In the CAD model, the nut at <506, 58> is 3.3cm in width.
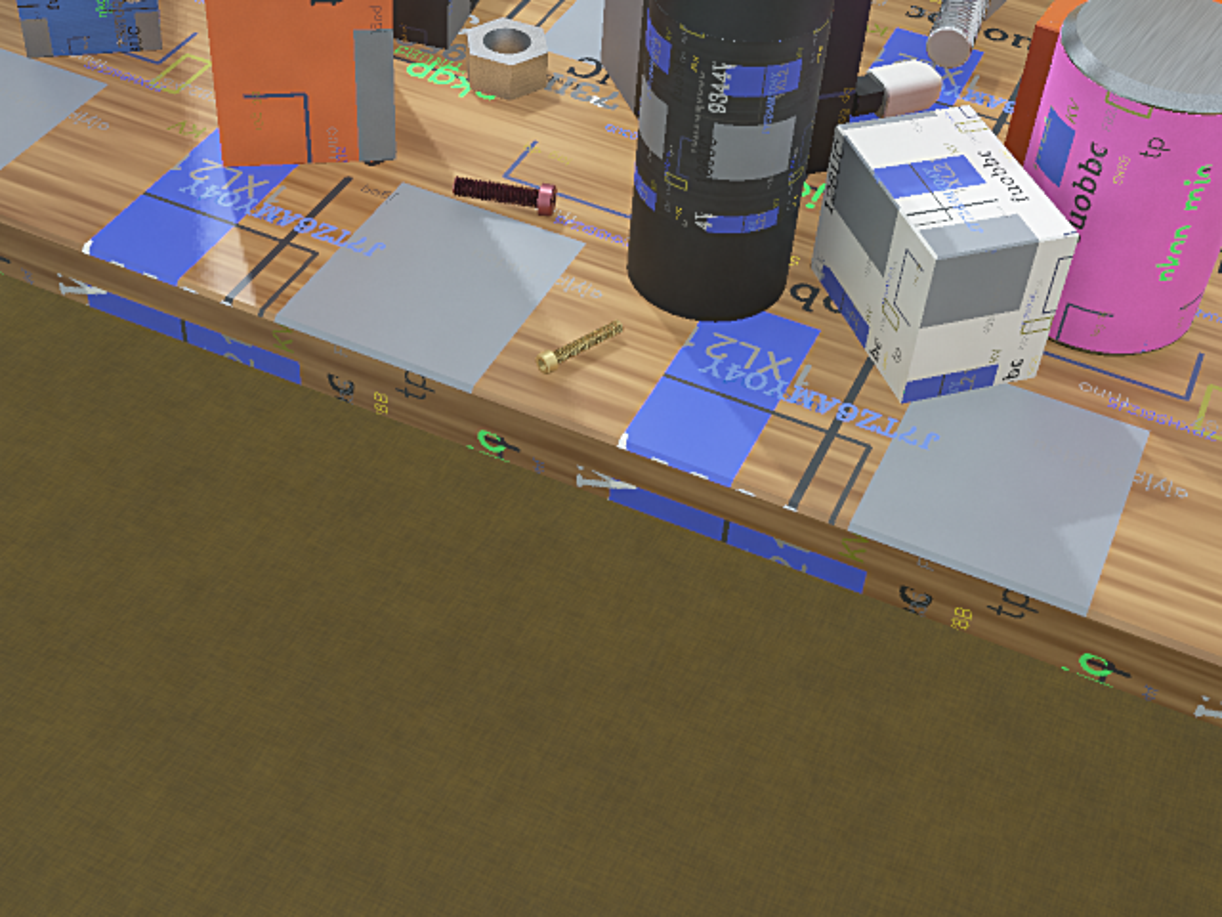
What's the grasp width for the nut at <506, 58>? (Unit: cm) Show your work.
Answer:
Physical size = 3.3 cm (from the question)
So the width is 3.3 cm.
